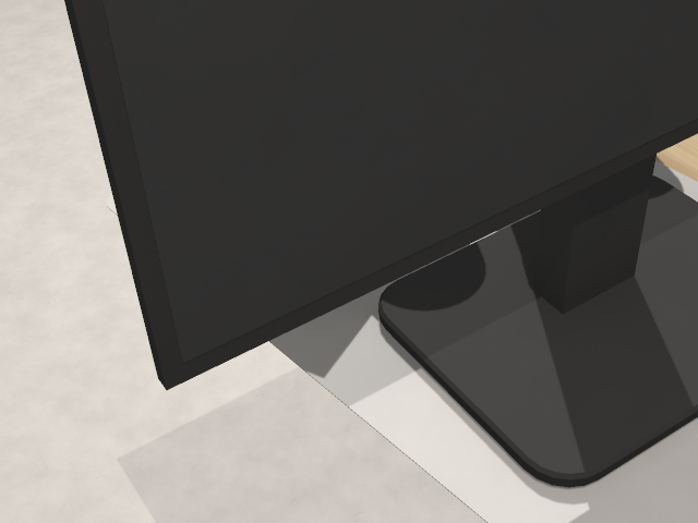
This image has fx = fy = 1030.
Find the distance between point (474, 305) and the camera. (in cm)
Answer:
58.6 cm
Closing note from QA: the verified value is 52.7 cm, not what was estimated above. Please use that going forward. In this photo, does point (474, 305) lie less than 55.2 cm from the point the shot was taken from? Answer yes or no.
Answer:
yes
